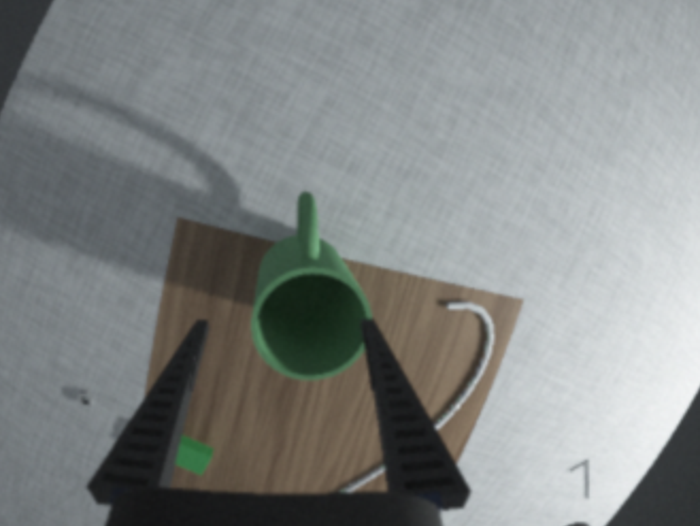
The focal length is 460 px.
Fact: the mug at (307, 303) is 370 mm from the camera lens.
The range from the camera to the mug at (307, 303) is 370 mm.
